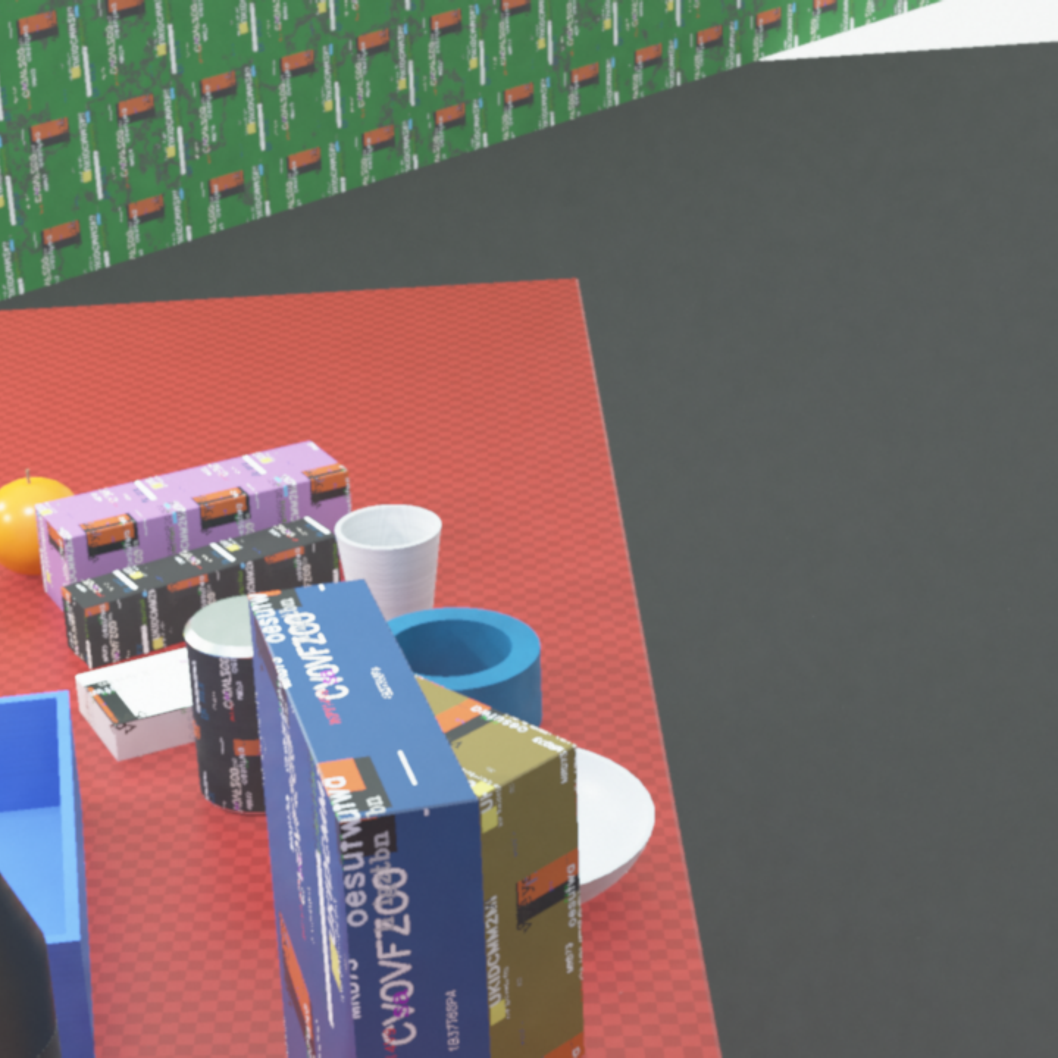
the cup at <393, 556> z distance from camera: 1.56 m
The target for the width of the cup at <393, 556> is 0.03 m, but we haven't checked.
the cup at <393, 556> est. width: 0.06 m
